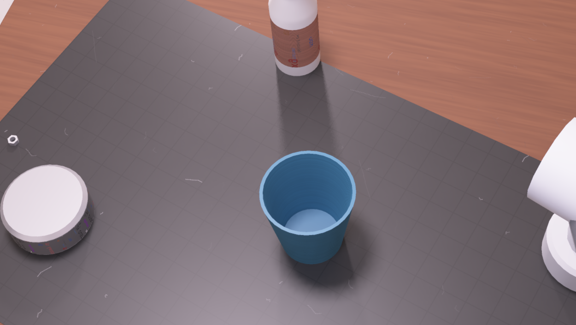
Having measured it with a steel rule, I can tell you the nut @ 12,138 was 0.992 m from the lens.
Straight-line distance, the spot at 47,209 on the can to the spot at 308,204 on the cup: 0.249 m.
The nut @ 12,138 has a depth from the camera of 0.992 m.
